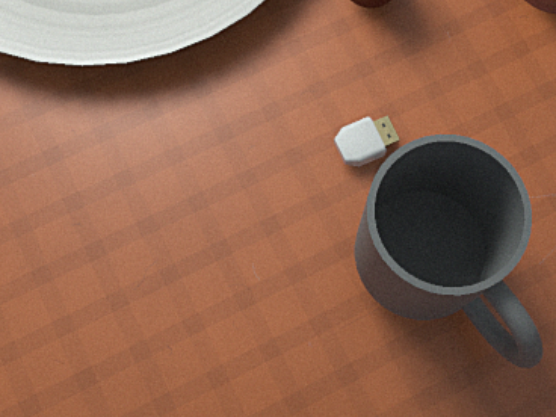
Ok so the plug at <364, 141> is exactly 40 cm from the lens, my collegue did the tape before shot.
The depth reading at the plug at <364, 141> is 40 cm.
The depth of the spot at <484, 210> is 37 cm.
